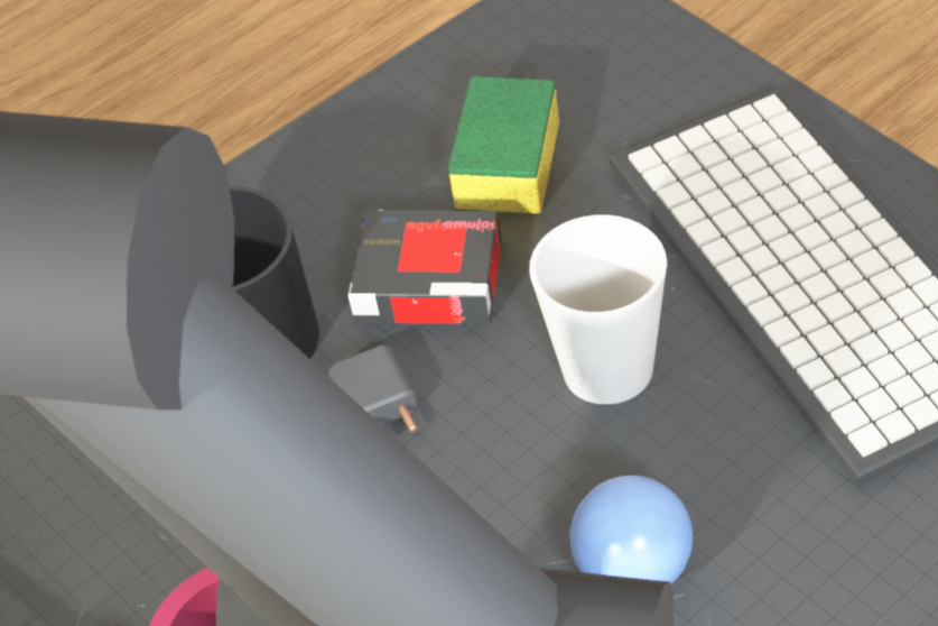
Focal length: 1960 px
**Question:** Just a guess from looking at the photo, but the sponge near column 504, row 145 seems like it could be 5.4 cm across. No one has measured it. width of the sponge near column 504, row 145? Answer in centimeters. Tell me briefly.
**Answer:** I'd say 6.2 cm.

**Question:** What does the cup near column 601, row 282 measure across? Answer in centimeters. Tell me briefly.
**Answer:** Approximately 7 cm.

